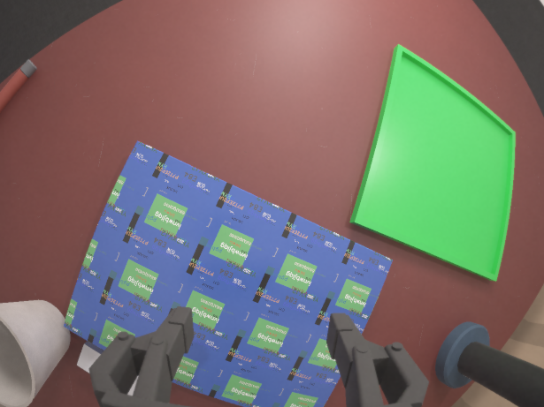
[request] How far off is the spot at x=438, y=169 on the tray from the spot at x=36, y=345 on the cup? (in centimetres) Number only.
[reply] 42.7
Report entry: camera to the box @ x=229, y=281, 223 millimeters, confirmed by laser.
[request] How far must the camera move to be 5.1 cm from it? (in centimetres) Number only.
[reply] 17.2
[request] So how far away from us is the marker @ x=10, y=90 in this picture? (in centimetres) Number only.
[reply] 20.9
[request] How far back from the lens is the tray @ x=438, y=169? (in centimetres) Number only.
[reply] 29.9
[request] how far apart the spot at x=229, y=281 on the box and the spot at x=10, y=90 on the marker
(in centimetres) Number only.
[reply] 31.7
